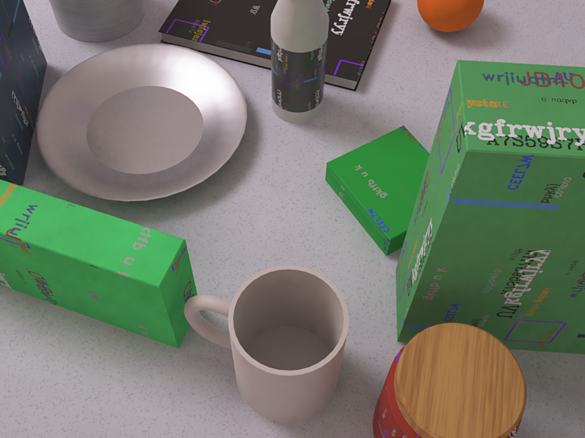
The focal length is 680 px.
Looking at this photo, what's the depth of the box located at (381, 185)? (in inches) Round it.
The camera sees the box located at (381, 185) at a depth of 21 inches.
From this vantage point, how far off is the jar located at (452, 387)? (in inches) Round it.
Measured from the camera, the jar located at (452, 387) is 15 inches away.
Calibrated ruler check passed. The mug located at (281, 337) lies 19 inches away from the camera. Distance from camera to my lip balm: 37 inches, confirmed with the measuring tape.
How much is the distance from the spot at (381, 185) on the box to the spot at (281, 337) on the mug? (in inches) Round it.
From the spot at (381, 185) on the box to the spot at (281, 337) on the mug it is 6 inches.
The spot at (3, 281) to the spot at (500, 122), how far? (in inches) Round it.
The segment joining the spot at (3, 281) and the spot at (500, 122) has a length of 15 inches.
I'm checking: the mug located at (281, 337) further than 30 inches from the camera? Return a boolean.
false
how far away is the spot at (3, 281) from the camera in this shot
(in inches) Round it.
The depth of the spot at (3, 281) is 20 inches.
